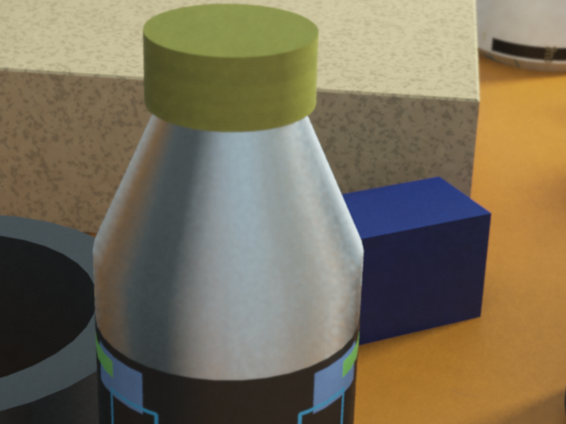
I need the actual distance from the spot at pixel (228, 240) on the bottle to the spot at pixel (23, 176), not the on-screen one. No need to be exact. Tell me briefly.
Approximately 10 inches.
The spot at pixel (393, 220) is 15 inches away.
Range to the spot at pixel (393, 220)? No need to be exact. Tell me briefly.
15 inches, as you mentioned.
